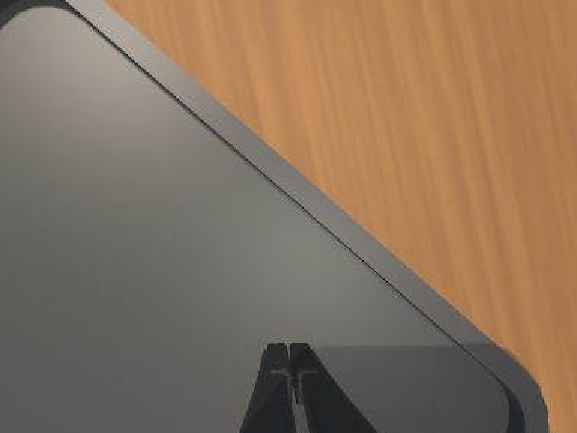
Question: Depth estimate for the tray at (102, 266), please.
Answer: 13.4 centimeters

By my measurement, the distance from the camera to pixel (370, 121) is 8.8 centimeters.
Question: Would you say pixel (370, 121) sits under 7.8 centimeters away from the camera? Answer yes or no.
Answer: no

